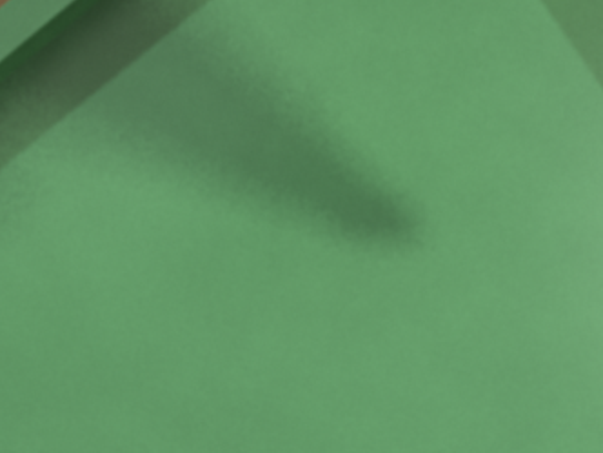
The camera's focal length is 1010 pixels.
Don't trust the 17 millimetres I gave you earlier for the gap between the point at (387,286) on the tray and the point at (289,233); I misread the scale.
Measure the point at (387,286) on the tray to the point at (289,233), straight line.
18 millimetres
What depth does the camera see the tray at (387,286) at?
161 millimetres
